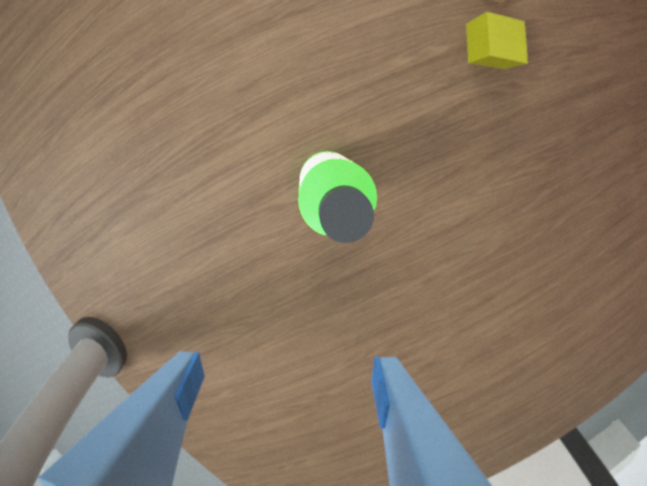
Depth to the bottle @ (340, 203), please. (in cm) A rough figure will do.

17 cm

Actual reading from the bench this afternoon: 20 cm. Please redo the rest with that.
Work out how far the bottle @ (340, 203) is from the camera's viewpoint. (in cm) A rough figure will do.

20 cm

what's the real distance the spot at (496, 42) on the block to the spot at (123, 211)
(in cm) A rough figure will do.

48 cm

